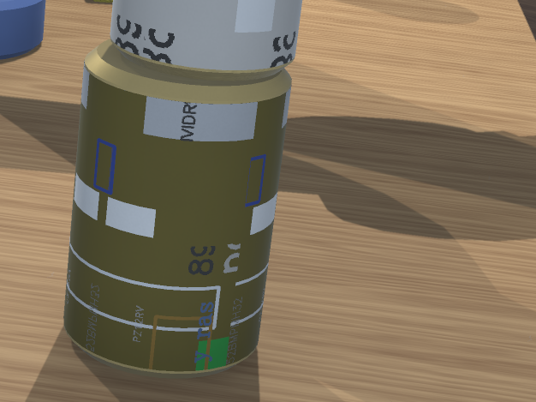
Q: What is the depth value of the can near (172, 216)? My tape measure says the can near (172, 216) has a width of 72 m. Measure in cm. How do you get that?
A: 72 m can't be right, so I'll go by the picture.
Real size ≈ 7.2 cm
Edges: (73, 200), (272, 226)
Apparent size = √((272 - 73)² + (226 - 200)²) = 201 px
Focal length ≈ 1570 px
Distance from the camera = focal length · real size / apparent size = 1570 · 7.2 / 201 = 56.2 cm
